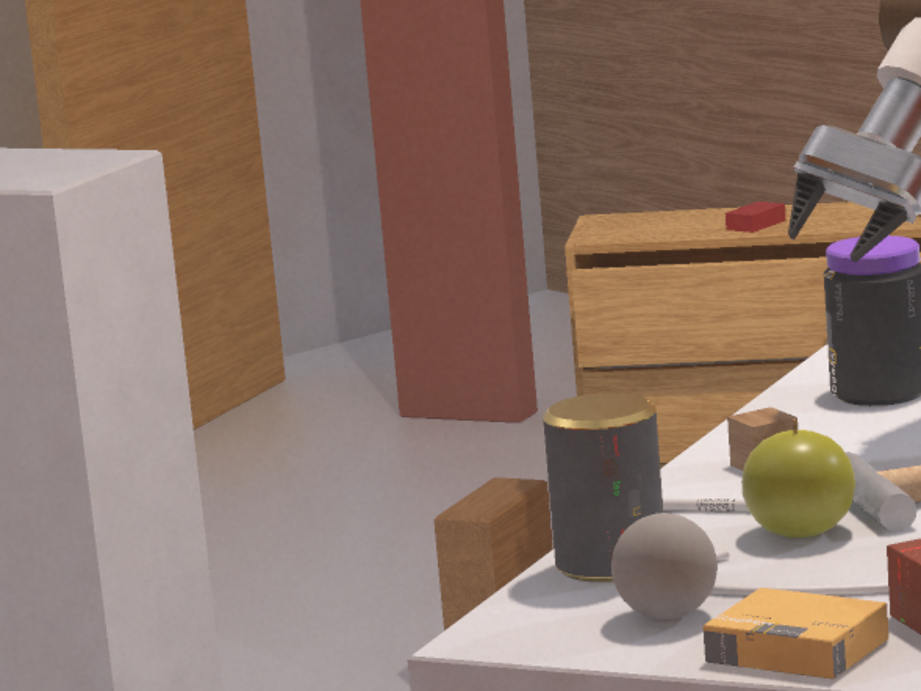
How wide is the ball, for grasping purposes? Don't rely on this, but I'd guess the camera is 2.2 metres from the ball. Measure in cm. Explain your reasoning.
Depth ≈ 199.7 cm
Endpoints: (612, 565), (716, 565)
Apparent size = 716 − 612 = 104 px
Focal length ≈ 3220 px
Real size = depth × apparent size / focal length = 199.7 × 104 / 3220 = 6.4 cm
